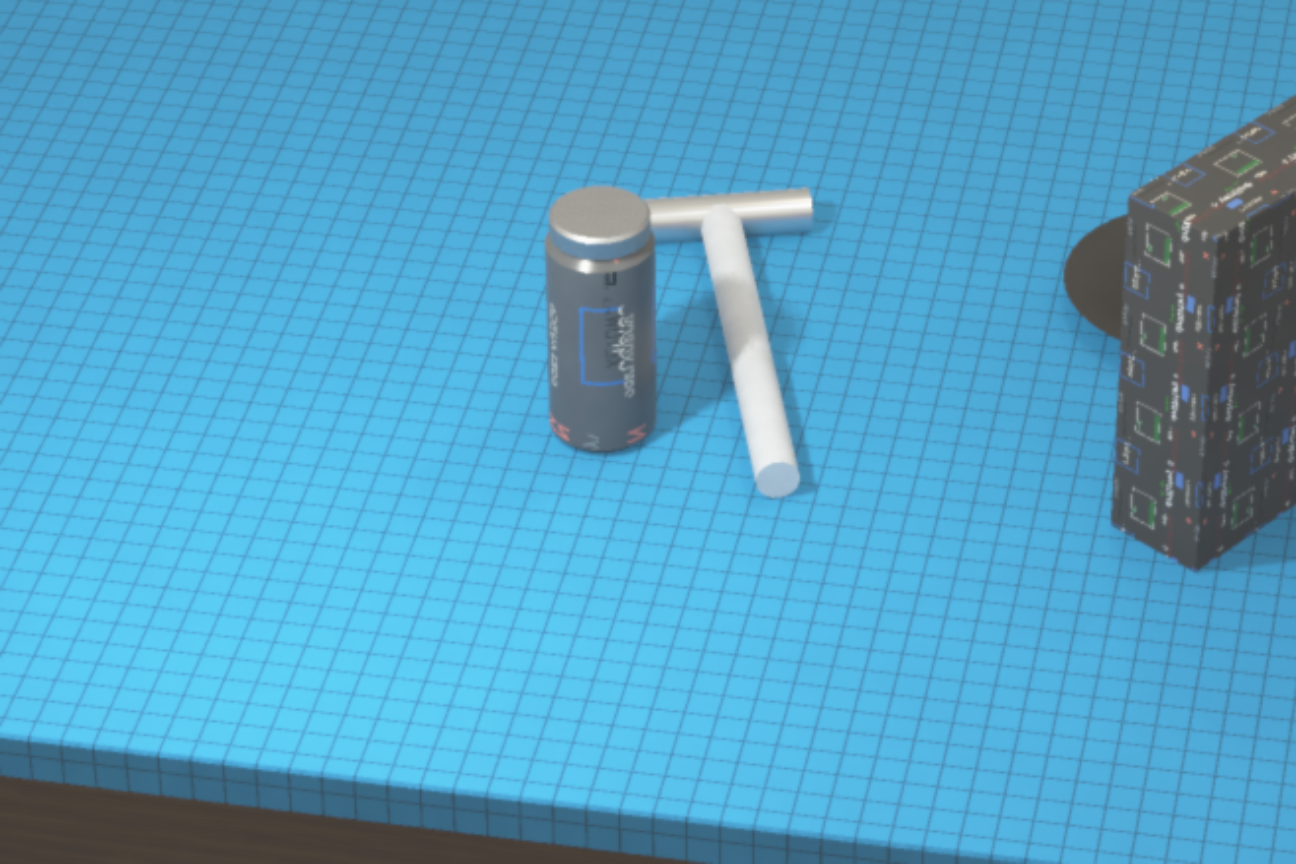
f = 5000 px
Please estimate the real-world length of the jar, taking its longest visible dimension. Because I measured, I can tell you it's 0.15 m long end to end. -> 0.15 m
